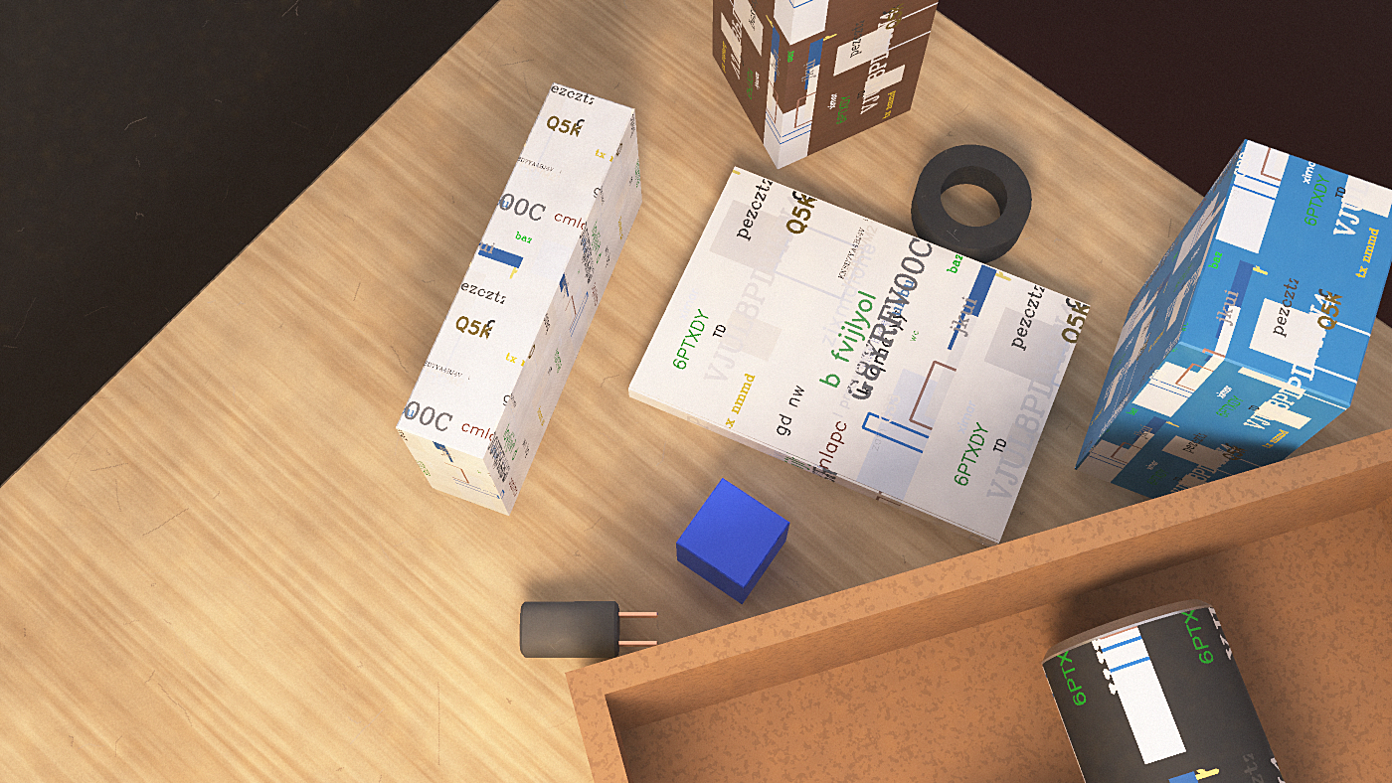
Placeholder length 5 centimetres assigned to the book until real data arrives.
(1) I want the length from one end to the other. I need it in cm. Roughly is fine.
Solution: 18 centimetres
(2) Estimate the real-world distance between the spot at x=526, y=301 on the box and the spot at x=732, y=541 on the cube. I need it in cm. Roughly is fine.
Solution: 14 centimetres
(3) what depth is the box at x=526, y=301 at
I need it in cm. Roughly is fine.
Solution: 64 centimetres
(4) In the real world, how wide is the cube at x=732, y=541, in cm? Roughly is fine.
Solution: 4 centimetres
